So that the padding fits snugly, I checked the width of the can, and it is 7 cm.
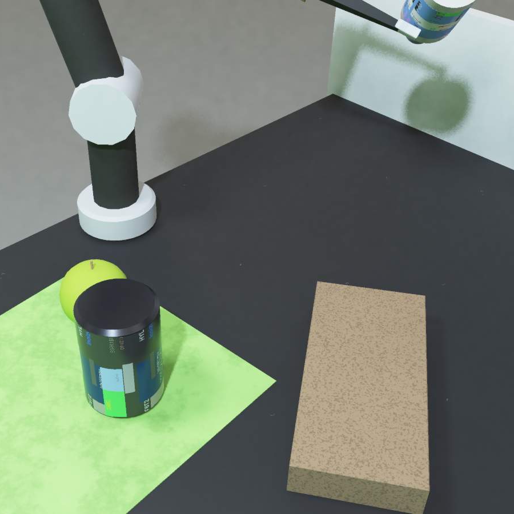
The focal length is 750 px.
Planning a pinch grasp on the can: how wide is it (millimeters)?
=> 70
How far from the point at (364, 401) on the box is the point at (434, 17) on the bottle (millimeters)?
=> 356
